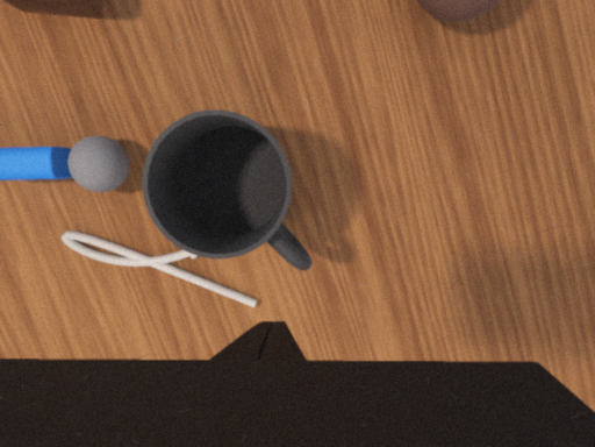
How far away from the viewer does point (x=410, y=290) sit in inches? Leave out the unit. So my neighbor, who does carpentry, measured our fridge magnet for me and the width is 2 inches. 13.4
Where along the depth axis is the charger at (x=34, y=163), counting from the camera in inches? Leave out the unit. 11.4
